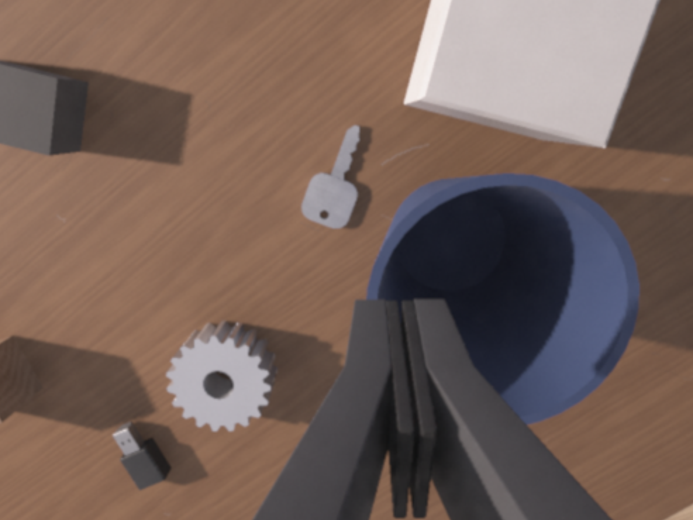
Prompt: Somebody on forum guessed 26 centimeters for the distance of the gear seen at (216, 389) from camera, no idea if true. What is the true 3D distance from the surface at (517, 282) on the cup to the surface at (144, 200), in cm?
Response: 15.9 centimeters.

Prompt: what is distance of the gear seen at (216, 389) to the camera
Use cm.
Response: 23.2 centimeters.

